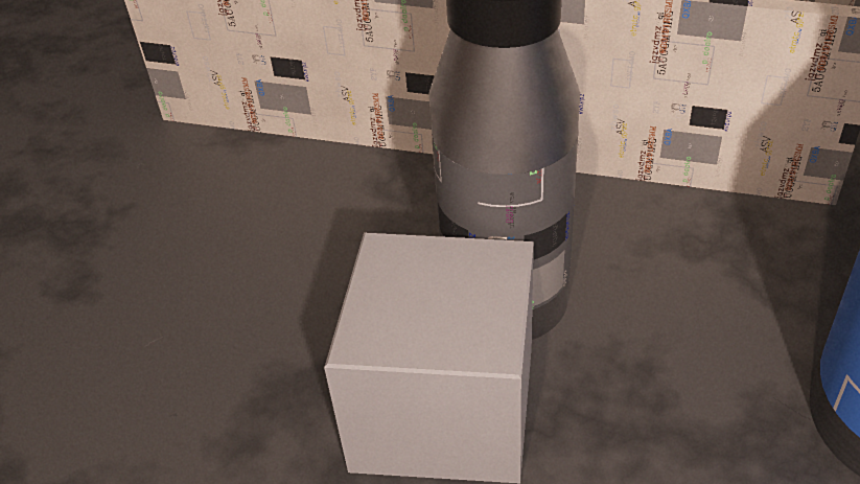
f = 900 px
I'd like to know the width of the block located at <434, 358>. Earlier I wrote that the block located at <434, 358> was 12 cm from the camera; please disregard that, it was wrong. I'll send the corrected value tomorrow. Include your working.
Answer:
Depth ~ 22.9 cm
Edges: (329, 350), (528, 362)
Span in the image = sqrt((528 - 329)**2 + (362 - 350)**2) = 199 px
Real span = depth * span in the image / focal length = 22.9 * 199 / 900 = 5.1 cm
